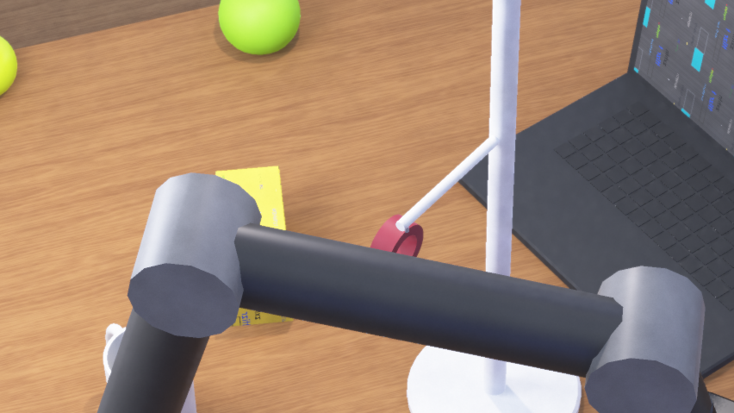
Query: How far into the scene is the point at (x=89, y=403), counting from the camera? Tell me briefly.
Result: It's about 7.7 ft away.
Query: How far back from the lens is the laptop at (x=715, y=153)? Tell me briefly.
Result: Depth: 8.3 ft.
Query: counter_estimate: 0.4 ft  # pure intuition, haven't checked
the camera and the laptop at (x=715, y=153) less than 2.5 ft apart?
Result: no
